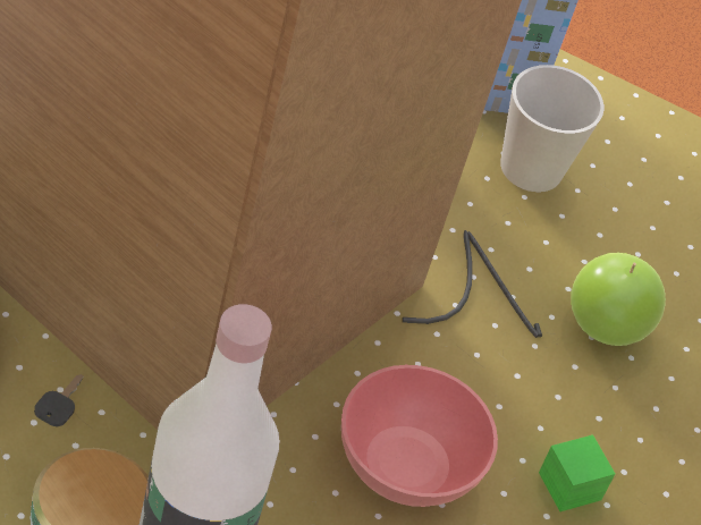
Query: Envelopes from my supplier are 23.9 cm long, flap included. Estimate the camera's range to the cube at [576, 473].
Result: About 141.8 cm.
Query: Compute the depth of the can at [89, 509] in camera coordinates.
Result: Somewhere near 132.2 cm.
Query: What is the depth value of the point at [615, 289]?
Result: It's about 150.4 cm away.
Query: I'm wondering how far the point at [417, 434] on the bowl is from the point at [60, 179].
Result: Somewhere around 33.6 cm.
